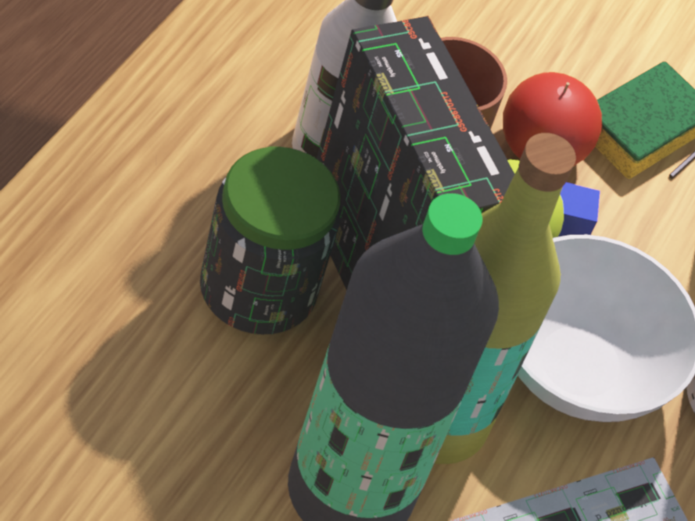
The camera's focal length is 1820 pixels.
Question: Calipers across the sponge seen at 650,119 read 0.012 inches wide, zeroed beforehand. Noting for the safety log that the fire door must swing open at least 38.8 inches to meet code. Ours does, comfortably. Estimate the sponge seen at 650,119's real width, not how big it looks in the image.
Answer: 0.012 inches can't be right. It looks like about 2.7 inches.

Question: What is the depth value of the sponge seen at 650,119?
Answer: Approximately 57.4 inches

